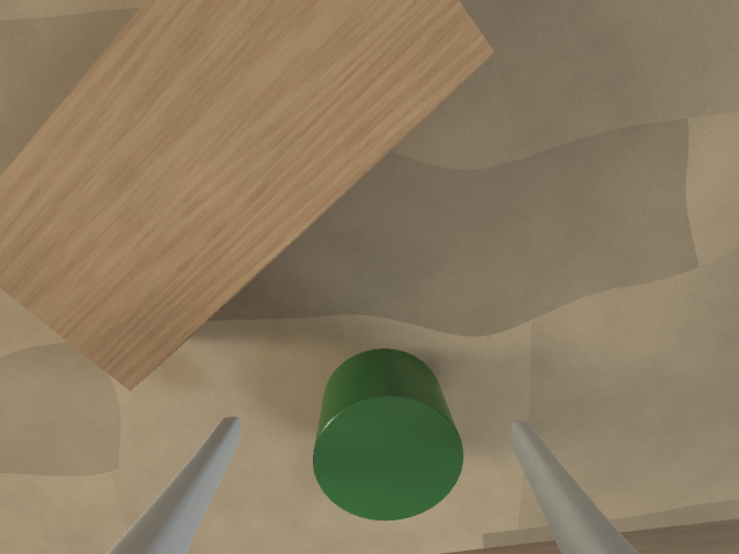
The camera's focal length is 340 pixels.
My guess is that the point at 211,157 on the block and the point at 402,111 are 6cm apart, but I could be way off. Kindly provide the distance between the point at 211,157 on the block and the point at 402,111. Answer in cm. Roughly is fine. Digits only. 4
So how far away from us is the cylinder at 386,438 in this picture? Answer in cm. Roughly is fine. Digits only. 10
